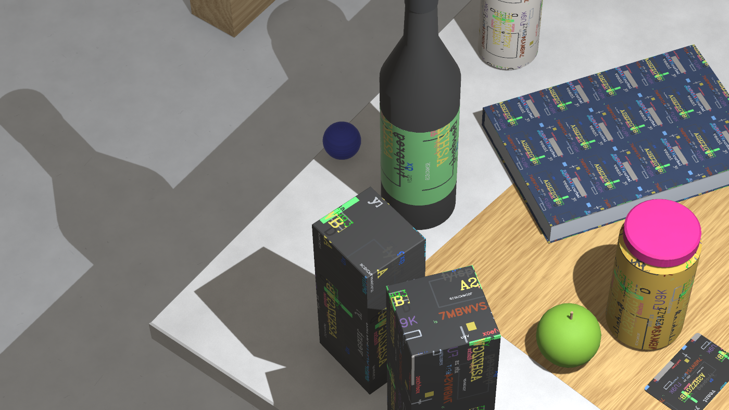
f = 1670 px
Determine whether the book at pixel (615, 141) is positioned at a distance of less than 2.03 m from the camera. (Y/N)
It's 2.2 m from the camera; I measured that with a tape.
N.
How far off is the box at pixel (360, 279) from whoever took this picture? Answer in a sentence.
The box at pixel (360, 279) sits 1.84 m from the camera.
